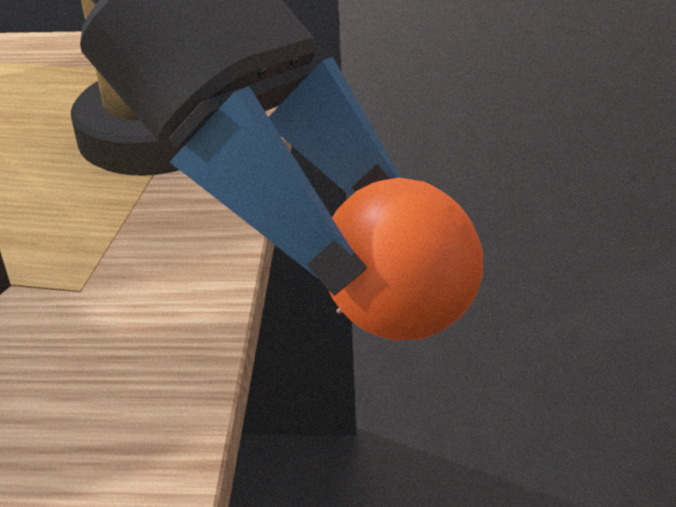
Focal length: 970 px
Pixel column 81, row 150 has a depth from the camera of 75.5 centimetres.
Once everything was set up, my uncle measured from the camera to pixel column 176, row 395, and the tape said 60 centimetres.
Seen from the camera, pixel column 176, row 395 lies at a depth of 60 centimetres.
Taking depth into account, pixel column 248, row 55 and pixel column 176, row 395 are 23.8 centimetres apart.
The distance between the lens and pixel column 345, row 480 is 180.7 centimetres.
